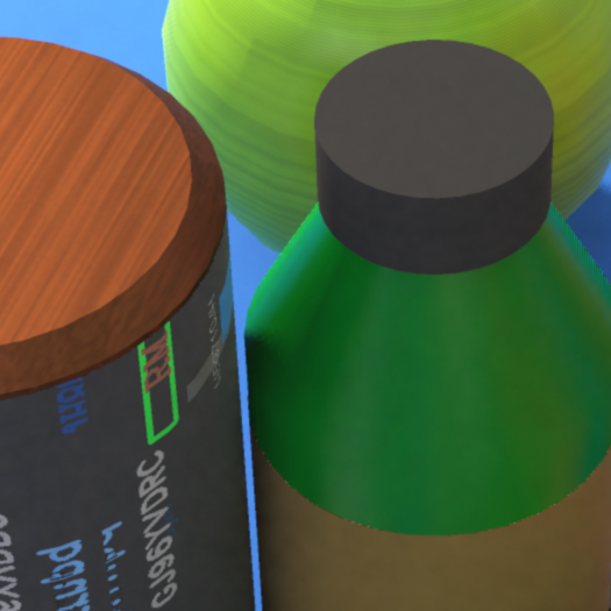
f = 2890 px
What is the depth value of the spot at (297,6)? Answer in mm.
469
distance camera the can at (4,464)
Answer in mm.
349
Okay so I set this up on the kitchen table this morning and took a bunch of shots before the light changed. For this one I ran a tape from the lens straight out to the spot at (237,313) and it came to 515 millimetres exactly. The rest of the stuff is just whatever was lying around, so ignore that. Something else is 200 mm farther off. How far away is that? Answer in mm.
715
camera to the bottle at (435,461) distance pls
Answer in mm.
370
